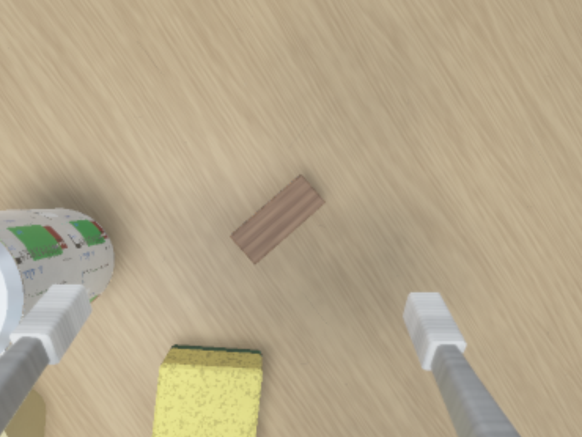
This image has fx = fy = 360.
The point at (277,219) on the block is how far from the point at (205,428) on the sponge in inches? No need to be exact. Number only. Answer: 6
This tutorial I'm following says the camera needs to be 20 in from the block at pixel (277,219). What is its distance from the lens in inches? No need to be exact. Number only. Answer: 10
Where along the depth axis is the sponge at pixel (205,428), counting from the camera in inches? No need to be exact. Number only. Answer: 9
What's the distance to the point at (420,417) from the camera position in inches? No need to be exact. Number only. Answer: 12
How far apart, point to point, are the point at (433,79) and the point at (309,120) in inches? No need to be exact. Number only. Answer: 4
